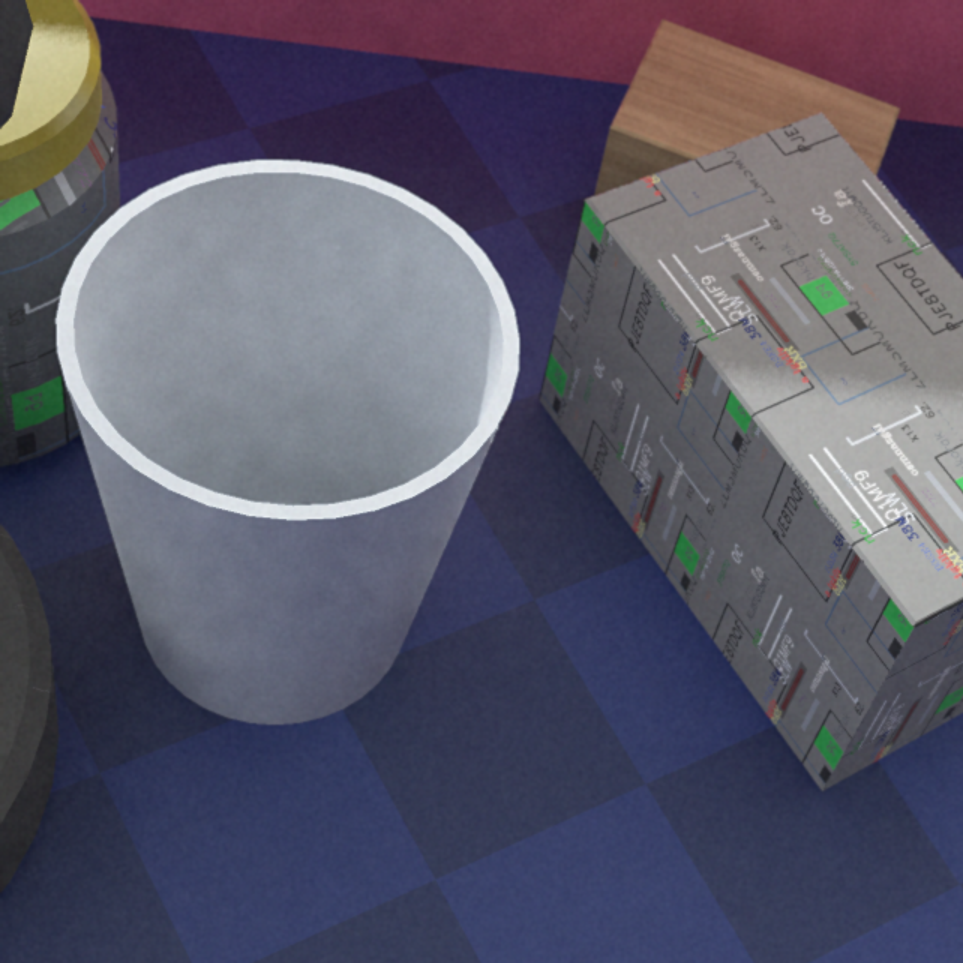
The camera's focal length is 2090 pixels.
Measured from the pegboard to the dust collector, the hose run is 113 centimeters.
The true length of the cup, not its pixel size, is 12 centimeters.
